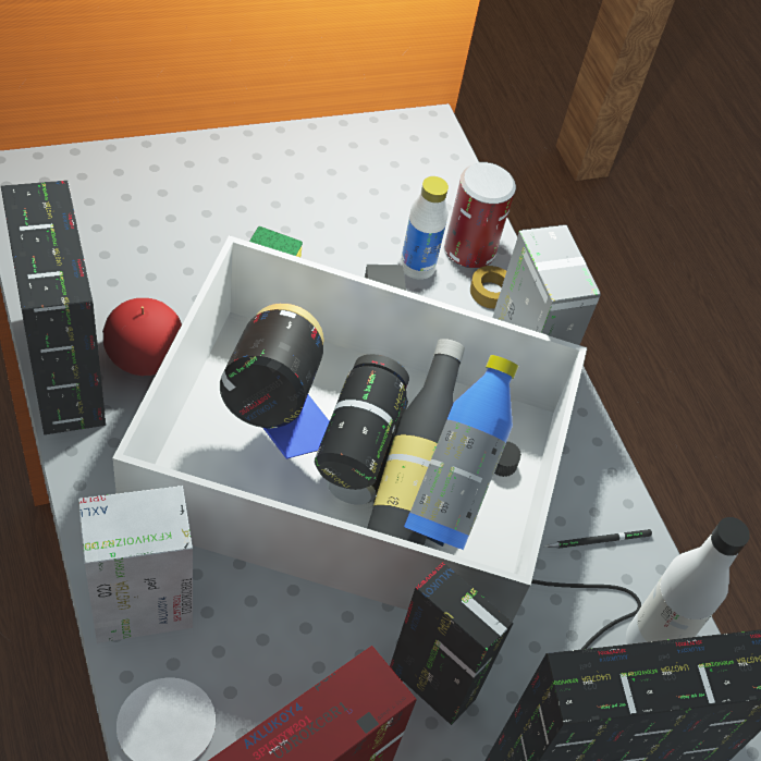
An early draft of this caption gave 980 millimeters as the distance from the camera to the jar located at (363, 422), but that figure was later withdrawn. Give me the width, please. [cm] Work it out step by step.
Distance ≈ 118.5 cm
Edges: (333, 410), (392, 433)
Apparent span = √((392 - 333)² + (433 - 410)²) = 63 px
Focal length ≈ 1200 px
Actual span = distance · apparent span / focal length = 118.5 · 63 / 1200 = 6.2 cm
